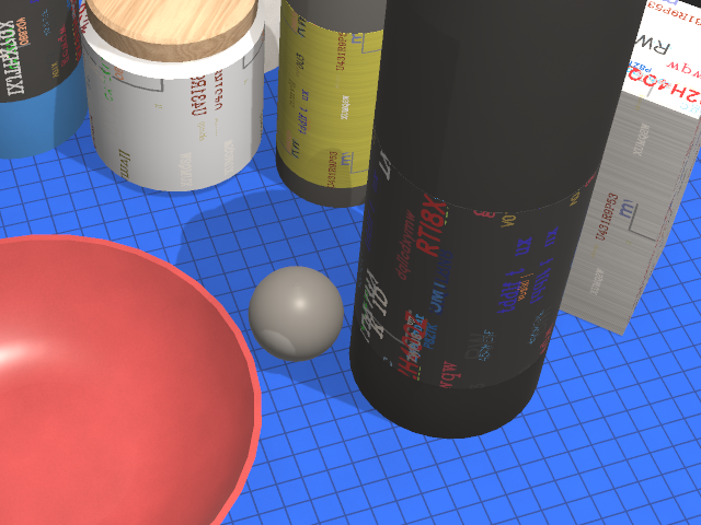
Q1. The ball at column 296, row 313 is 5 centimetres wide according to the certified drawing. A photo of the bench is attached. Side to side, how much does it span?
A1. 5 centimetres.

